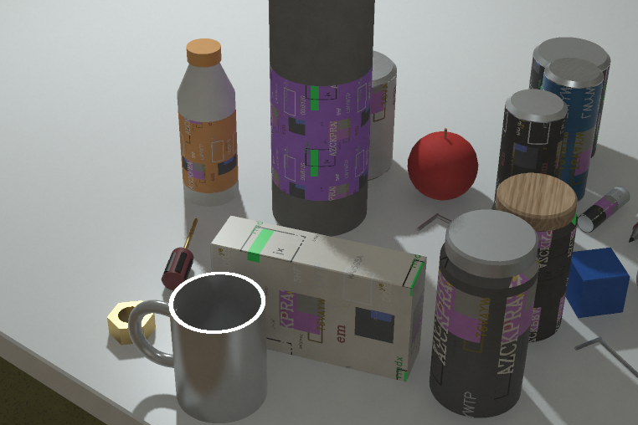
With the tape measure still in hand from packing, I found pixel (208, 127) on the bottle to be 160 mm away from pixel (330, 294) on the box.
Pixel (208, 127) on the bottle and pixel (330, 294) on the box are 160 mm apart.
